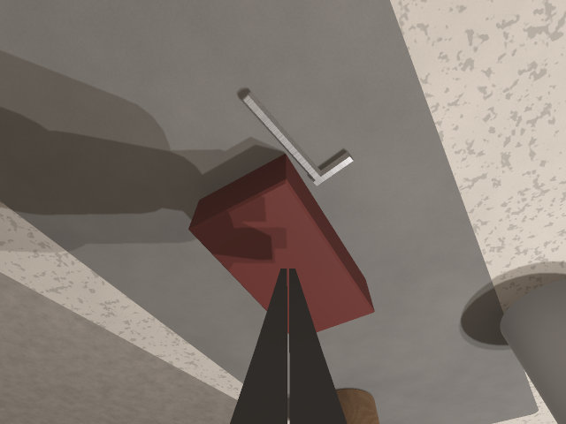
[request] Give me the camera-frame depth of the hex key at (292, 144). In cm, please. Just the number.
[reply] 15.3
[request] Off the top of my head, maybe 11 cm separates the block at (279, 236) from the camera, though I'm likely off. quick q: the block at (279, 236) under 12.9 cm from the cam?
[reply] No.
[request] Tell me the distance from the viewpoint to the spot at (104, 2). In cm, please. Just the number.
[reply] 12.5
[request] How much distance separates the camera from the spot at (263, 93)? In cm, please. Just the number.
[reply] 14.4
